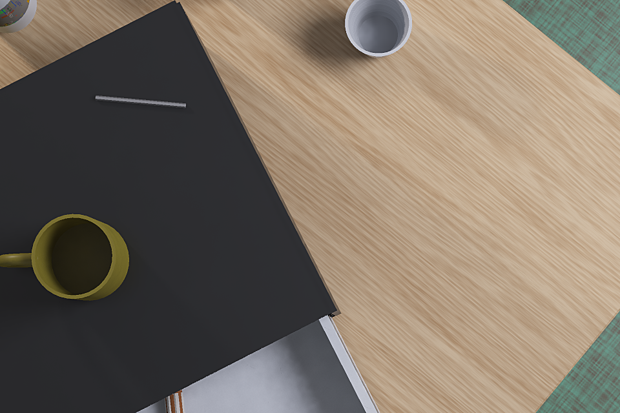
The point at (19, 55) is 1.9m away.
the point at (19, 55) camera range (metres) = 1.9
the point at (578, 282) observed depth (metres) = 1.87
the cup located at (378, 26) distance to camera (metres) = 1.89
